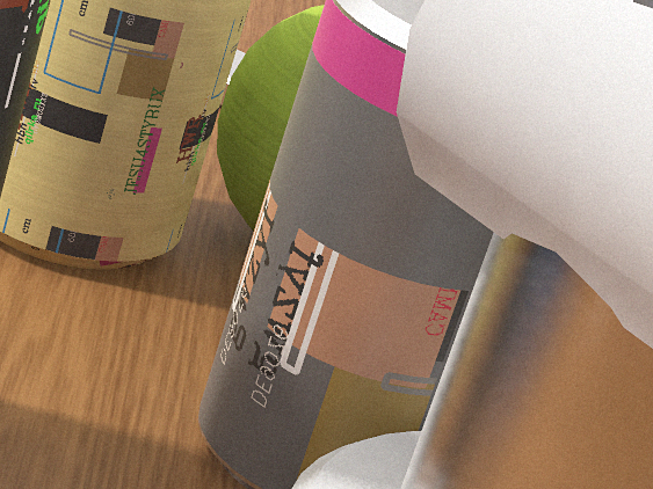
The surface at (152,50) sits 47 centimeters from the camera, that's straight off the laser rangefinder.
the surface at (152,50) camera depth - 47 centimeters
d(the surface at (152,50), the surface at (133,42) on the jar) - 0.5 centimeters
